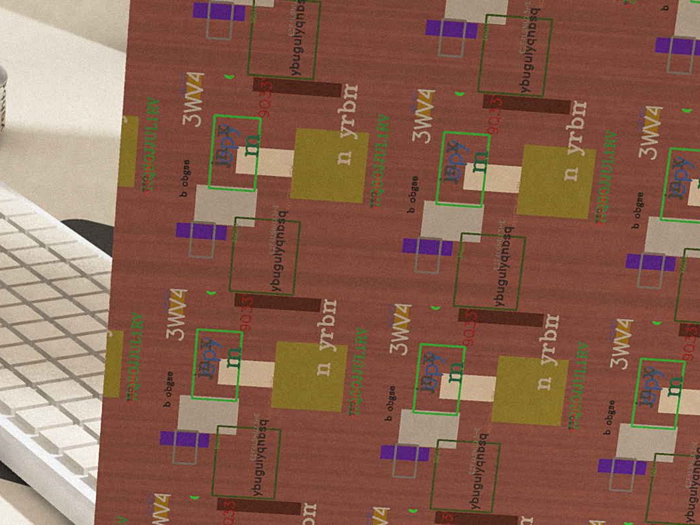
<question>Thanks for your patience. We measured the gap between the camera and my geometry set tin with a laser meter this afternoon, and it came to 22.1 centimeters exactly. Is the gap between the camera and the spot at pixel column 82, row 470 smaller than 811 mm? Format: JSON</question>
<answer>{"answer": false}</answer>
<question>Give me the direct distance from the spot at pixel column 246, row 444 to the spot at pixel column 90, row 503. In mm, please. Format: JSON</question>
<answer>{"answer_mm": 165}</answer>
